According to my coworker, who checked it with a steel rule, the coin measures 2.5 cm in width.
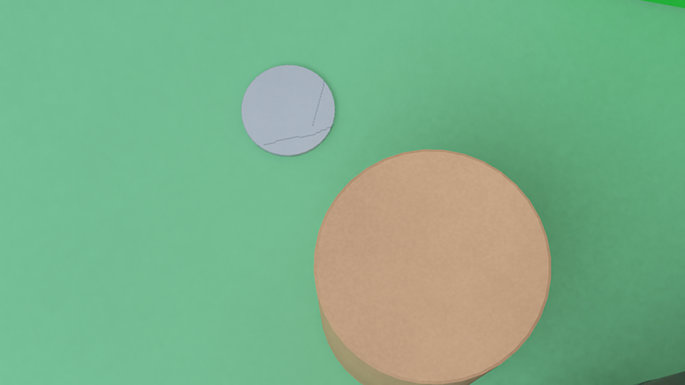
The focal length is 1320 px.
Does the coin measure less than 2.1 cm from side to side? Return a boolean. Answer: False
